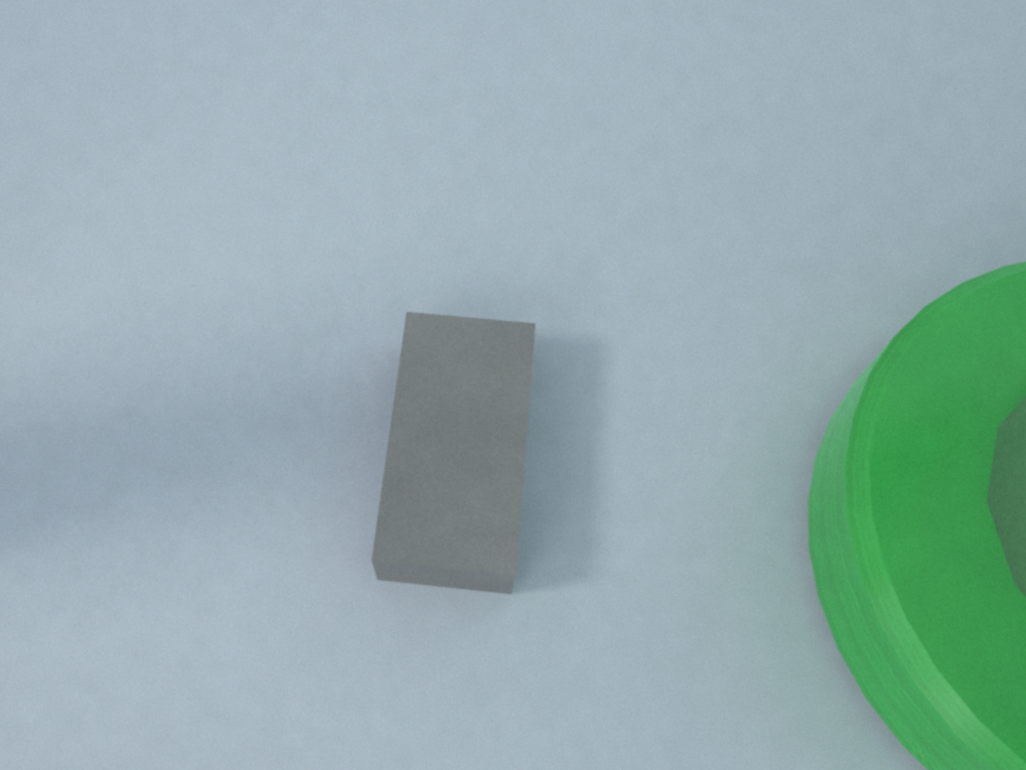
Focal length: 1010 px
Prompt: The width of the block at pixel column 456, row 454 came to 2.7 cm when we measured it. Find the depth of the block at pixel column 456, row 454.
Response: around 19.9 cm

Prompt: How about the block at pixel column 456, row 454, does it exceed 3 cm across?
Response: no

